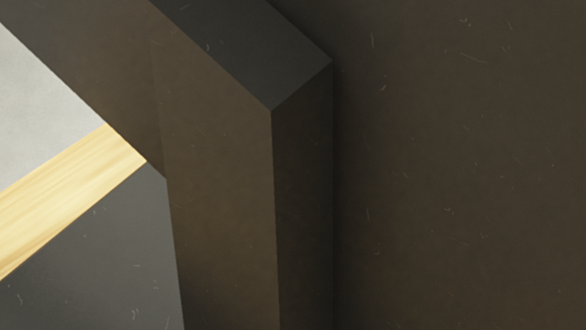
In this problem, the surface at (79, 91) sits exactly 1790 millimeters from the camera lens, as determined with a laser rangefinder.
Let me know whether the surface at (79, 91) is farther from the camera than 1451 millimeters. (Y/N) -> Y
